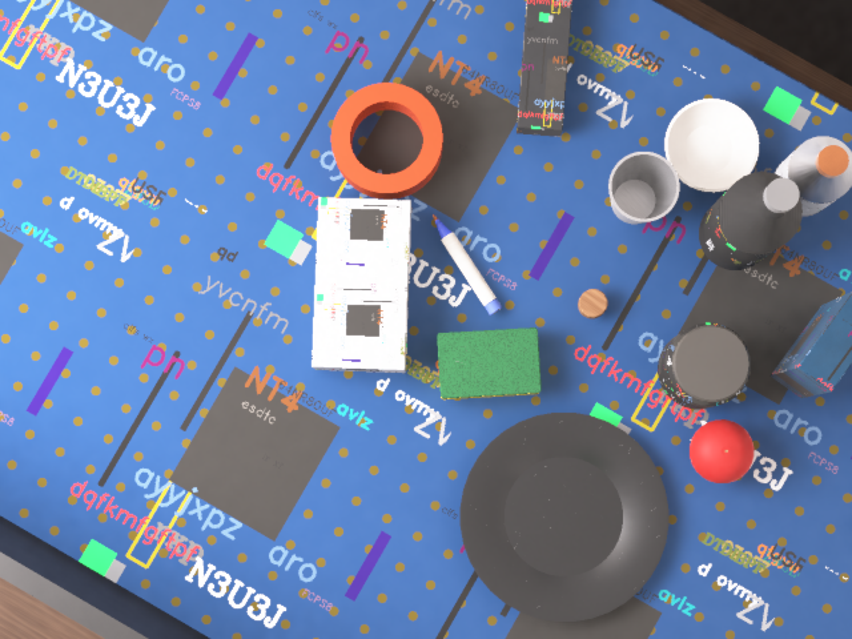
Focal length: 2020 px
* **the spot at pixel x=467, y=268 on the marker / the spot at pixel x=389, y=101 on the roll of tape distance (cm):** 19
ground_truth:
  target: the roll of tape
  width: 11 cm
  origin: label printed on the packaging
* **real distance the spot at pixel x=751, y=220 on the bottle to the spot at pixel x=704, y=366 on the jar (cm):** 16
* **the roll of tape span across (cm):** 11
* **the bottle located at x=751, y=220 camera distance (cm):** 183
